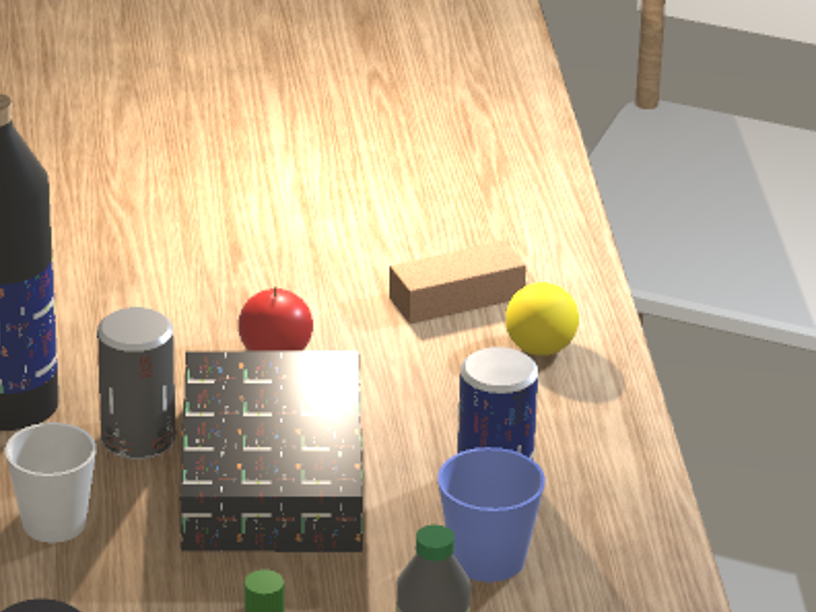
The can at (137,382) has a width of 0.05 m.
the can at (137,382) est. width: 0.05 m
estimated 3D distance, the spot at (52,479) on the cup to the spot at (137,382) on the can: 0.11 m
